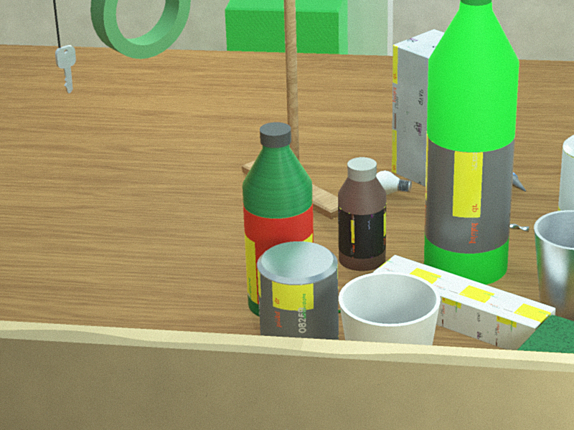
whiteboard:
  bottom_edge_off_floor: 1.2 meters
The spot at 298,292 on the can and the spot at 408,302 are 0.101 meters apart.
